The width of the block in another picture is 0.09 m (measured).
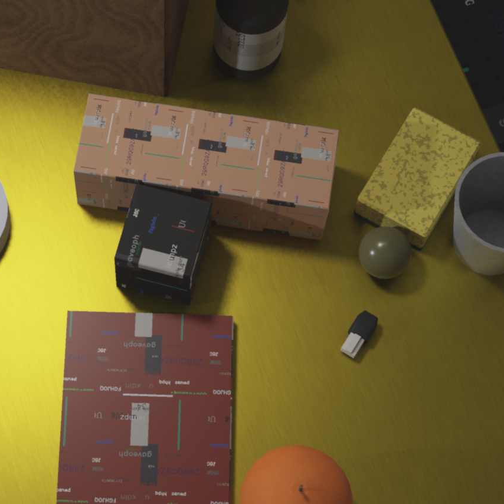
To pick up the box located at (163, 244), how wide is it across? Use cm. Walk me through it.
Distance ≈ 121.1 cm
Edges: (121, 233), (204, 254)
Span in the image = √((204 - 121)² + (254 - 233)²) = 86 px
Focal length ≈ 1640 px
True span = distance · span in the image / focal length = 121.1 · 86 / 1640 = 6.4 cm
